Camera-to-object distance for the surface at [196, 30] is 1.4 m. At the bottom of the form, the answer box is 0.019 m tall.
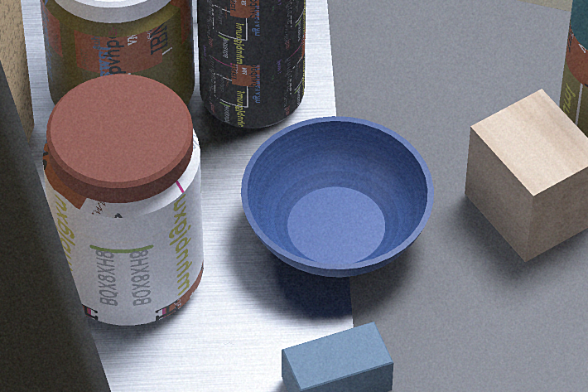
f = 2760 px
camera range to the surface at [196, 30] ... 1.4 m.
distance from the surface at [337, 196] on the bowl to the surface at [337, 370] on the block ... 0.1 m.
